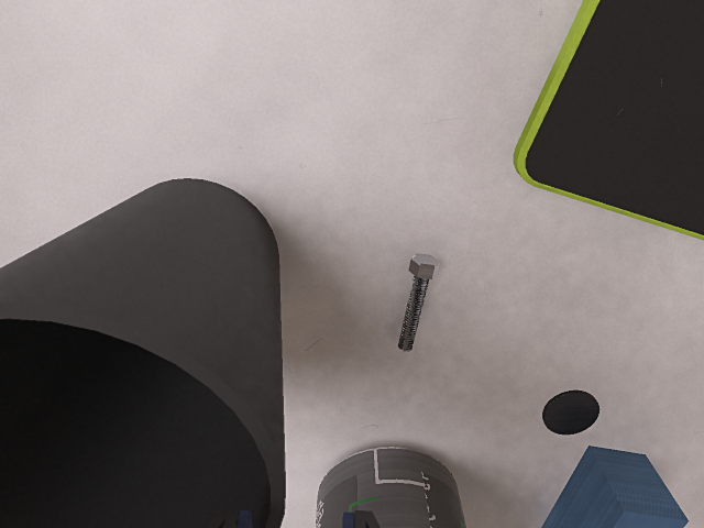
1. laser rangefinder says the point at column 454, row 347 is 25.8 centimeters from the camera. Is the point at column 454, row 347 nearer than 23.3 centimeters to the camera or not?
No
